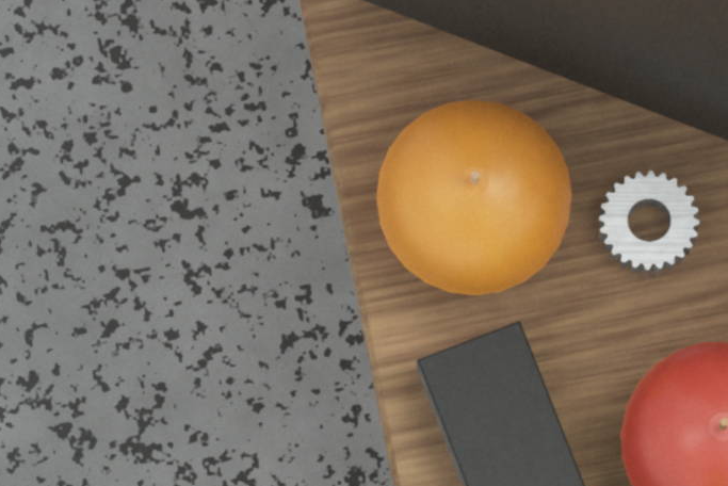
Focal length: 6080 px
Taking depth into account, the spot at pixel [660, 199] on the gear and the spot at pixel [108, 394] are 3 ft apart.
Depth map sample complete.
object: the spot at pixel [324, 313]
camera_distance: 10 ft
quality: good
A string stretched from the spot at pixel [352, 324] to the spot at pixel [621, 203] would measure 3 ft.
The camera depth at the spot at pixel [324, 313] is 10 ft.
